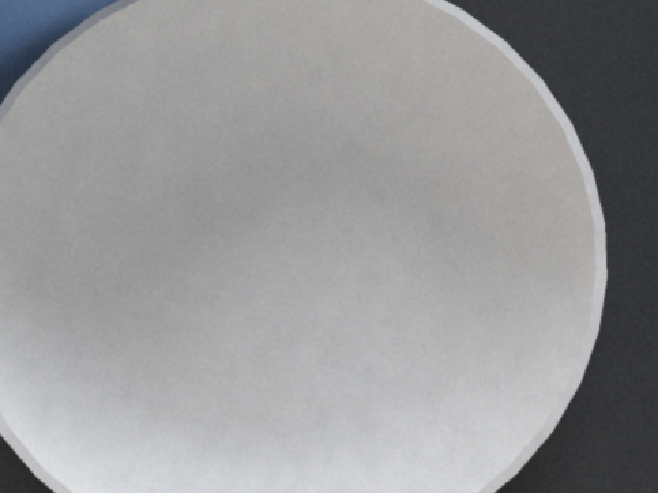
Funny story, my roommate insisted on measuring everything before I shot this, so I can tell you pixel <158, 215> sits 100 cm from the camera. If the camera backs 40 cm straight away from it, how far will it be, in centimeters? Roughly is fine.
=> That would be 140 cm.
